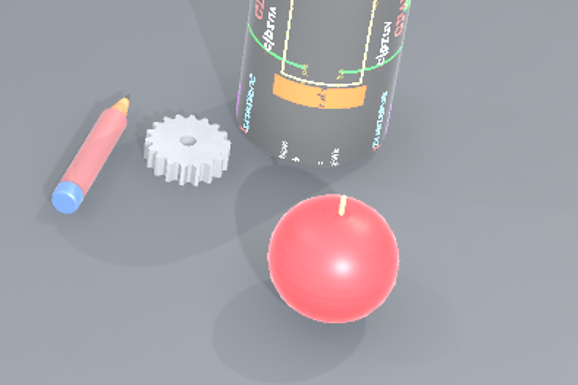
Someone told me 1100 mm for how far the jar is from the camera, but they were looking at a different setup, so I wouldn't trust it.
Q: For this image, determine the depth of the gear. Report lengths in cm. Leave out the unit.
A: 104.6
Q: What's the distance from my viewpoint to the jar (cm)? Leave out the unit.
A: 99.6
